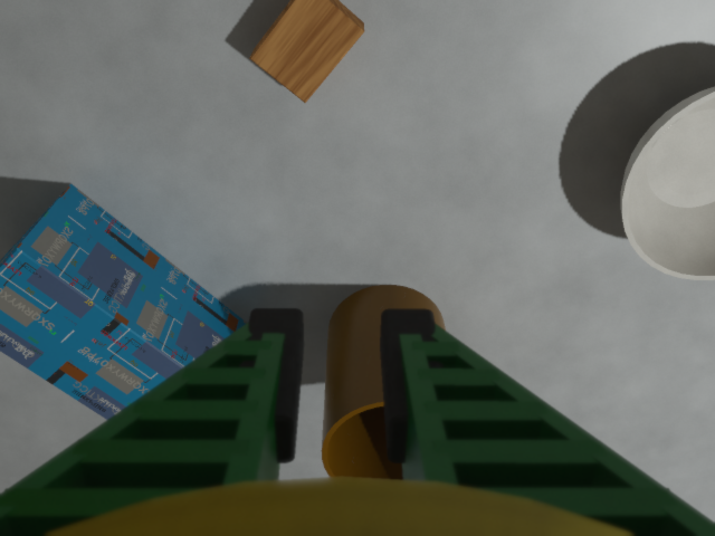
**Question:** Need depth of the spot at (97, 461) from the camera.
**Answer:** The spot at (97, 461) sits about 7 cm away.

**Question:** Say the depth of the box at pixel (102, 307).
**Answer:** About 36 cm.

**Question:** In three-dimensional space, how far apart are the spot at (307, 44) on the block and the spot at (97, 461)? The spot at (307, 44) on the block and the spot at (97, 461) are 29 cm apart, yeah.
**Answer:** It's 29 cm.

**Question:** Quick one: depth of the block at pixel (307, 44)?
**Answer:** It's 33 cm away.

